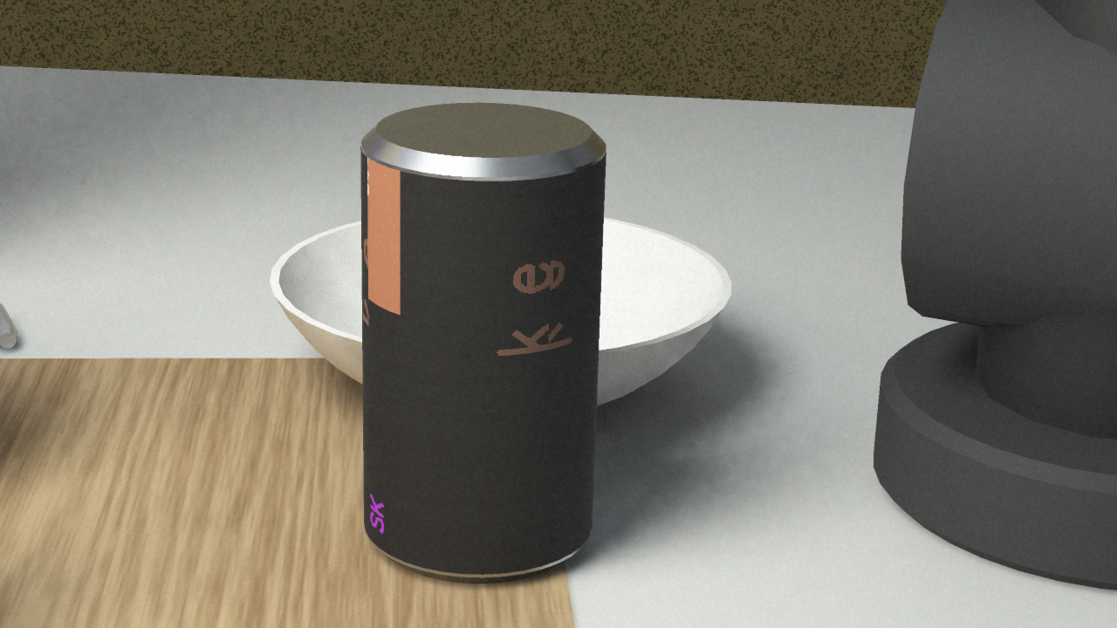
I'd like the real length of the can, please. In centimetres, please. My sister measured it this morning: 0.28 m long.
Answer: 28 cm
